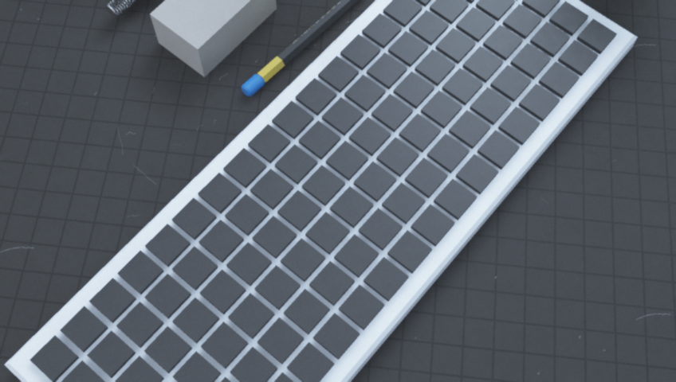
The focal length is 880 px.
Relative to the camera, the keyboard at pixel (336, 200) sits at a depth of 45cm.
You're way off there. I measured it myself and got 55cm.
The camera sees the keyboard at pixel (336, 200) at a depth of 55cm.
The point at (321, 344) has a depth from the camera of 51cm.
